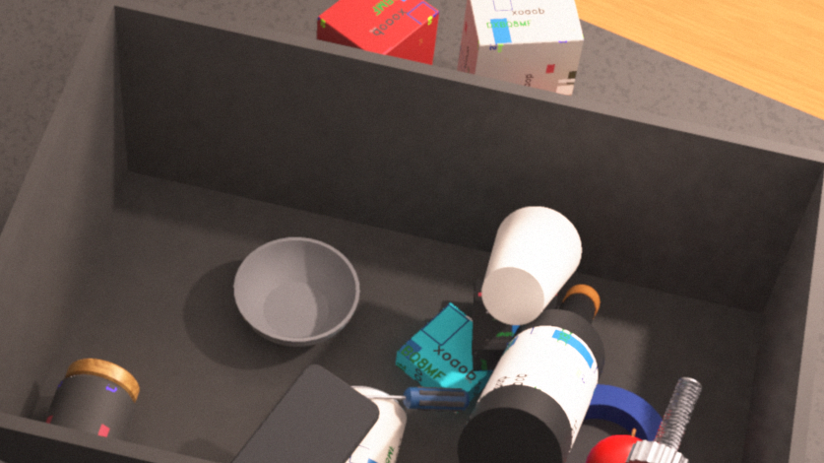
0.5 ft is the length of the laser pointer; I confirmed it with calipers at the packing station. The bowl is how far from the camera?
approximately 5.3 ft
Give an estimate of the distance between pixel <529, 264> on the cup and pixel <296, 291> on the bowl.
approximately 0.8 ft
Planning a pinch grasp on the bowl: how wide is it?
approximately 0.3 ft
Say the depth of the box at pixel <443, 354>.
approximately 5.2 ft
